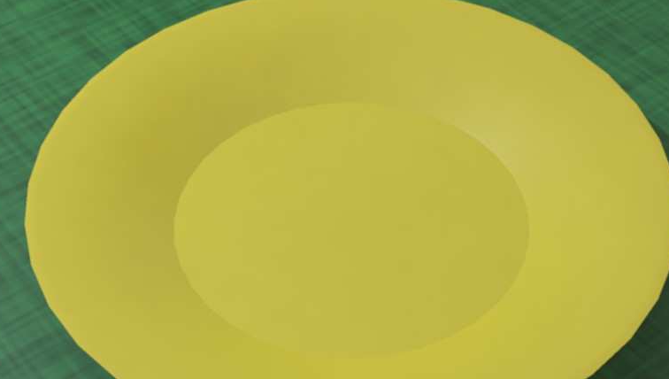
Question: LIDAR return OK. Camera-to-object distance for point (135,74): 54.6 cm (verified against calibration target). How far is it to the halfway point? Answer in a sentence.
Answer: Going by the figure you gave, it's 27.3 cm.

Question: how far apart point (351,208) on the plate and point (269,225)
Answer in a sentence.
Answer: From point (351,208) on the plate to point (269,225) it is 3.1 cm.

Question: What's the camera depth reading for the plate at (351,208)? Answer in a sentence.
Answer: Measured from the camera, the plate at (351,208) is 51.6 cm away.

